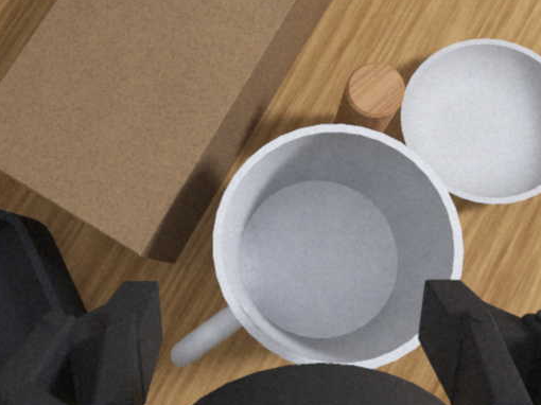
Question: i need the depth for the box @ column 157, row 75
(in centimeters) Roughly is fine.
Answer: 22 cm

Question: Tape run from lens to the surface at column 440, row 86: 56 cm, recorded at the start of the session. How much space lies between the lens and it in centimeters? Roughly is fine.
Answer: 56 cm

